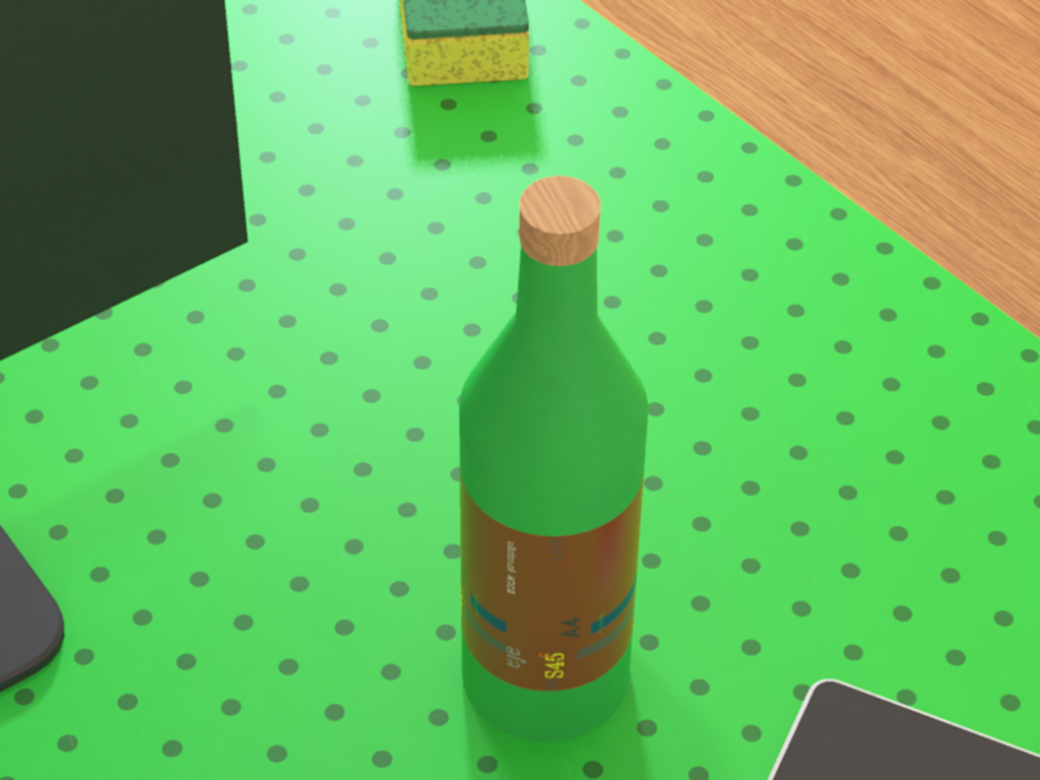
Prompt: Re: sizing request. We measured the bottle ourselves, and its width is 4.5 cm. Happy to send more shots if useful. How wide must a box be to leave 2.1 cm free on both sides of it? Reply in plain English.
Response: That would be 8.7 cm.

